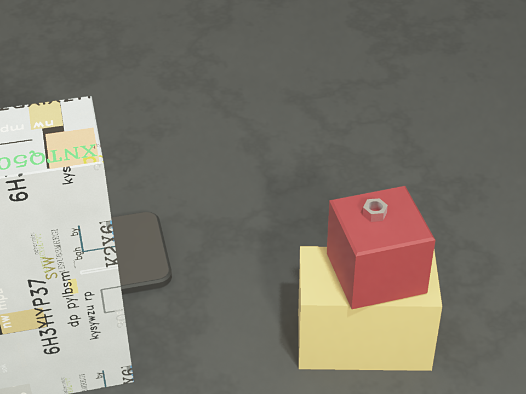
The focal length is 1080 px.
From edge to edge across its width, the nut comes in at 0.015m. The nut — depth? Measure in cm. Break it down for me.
Physical size = 1.5 cm (given)
Edges: (362, 210), (386, 210)
Size in pixels = 386 − 362 = 24 px
Distance = focal length × physical size ÷ size in pixels = 1080 × 1.5 ÷ 24 = 67.5 cm
